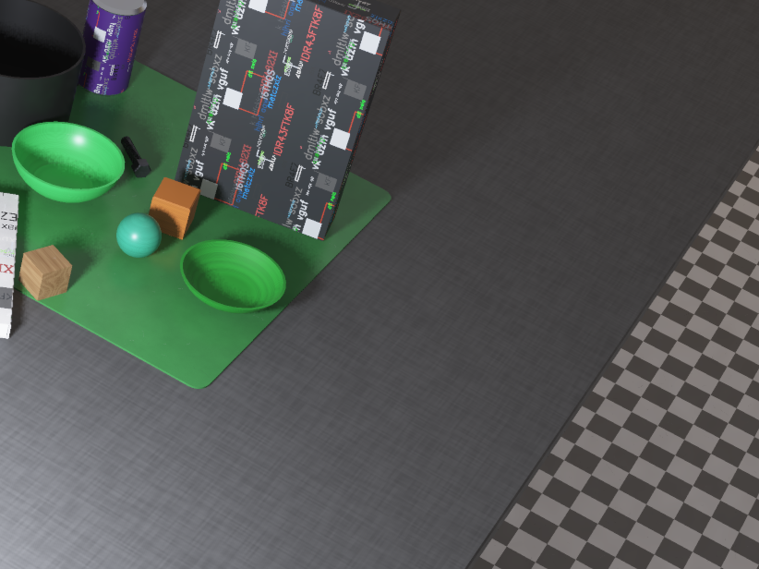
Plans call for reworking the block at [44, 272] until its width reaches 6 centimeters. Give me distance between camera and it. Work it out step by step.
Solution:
Real size ≈ 5.8 cm
Edge pixels: (18, 280), (70, 265)
Size in the image = sqrt((70 - 18)^2 + (280 - 265)^2) = 54 px
Focal length ≈ 2000 px
Distance from the camera = focal length * real size / size in the image = 2000 * 5.8 / 54 = 214.8 cm
